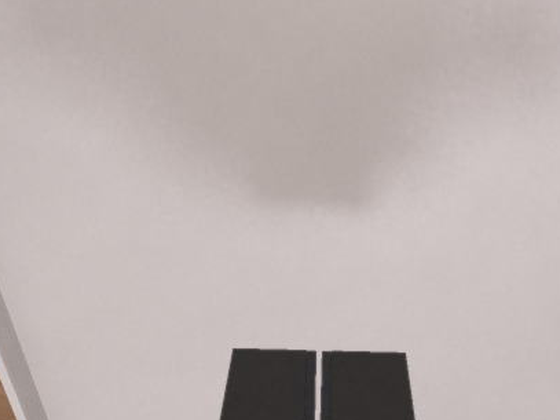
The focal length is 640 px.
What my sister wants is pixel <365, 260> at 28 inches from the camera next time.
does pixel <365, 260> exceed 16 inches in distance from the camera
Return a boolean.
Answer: False
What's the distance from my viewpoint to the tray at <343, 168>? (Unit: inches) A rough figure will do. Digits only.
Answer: 6
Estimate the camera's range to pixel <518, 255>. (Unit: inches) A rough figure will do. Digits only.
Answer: 6
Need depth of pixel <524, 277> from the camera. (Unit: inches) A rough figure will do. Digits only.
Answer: 6
